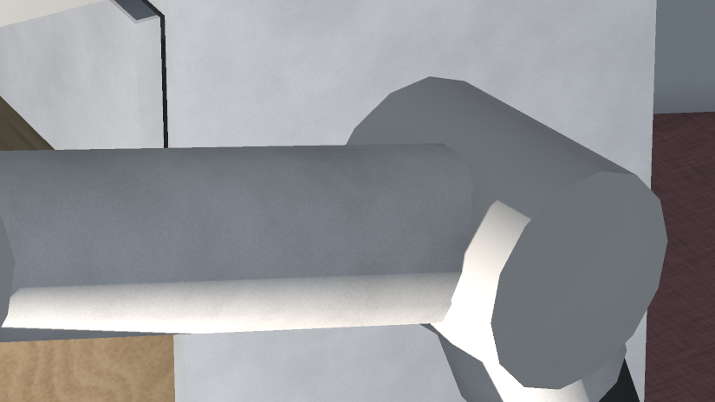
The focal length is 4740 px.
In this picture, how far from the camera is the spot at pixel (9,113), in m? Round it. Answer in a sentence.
It's about 2.4 metres away.
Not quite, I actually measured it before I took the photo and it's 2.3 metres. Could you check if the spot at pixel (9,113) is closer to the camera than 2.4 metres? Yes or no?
Yes
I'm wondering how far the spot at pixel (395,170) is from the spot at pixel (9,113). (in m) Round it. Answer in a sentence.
It comes to 0.9 metres.
